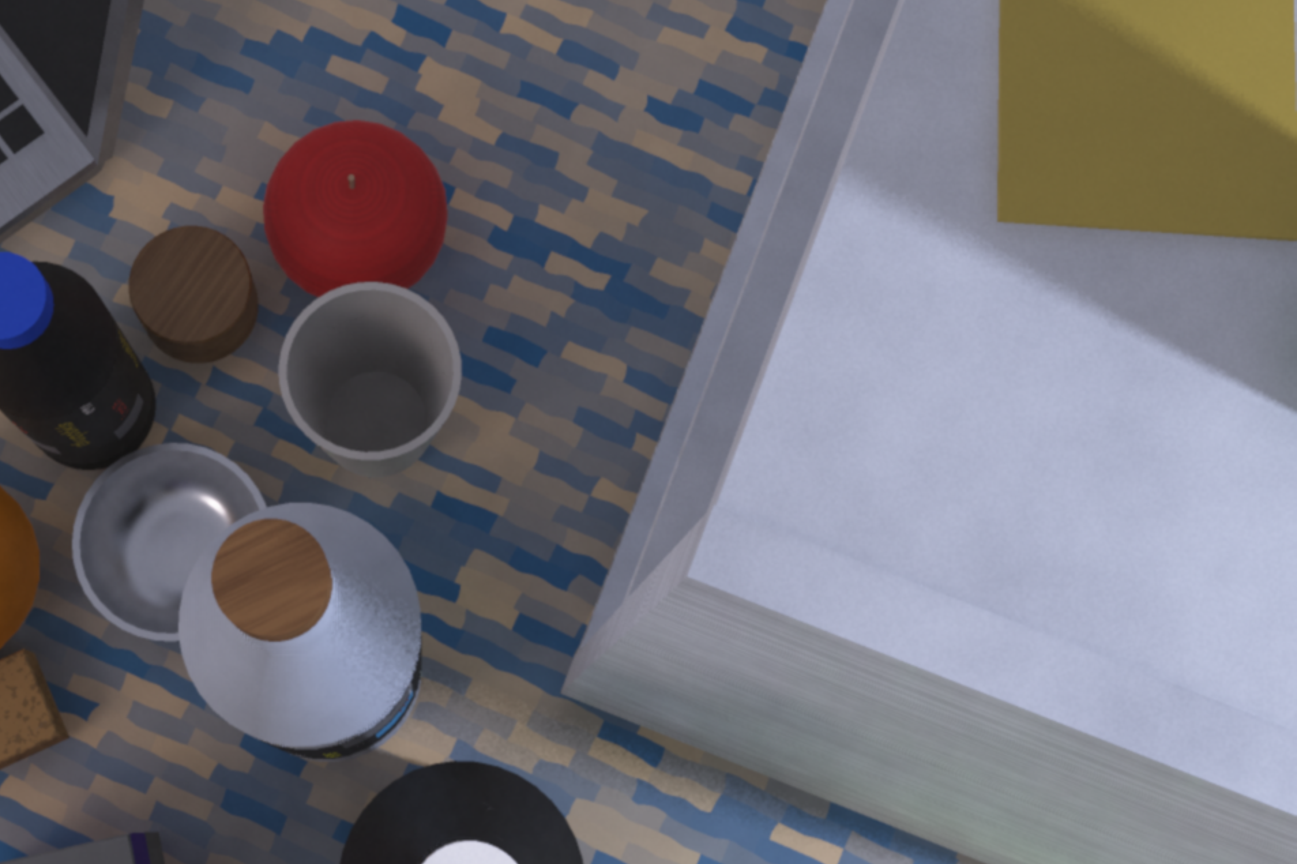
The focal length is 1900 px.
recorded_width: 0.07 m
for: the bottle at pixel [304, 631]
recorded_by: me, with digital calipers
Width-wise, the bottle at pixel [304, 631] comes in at 0.07 m.
